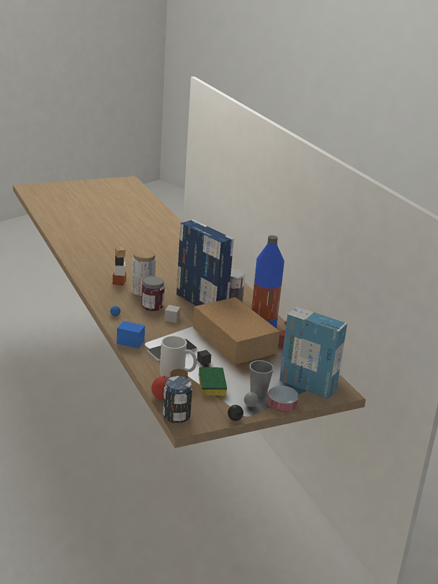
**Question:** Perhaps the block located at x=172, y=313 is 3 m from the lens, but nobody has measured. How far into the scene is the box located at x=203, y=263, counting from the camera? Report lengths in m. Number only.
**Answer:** 2.7

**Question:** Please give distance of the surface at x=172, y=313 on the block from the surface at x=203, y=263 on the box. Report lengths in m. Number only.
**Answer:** 0.2

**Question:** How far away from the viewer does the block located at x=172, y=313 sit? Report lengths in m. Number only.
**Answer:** 2.6

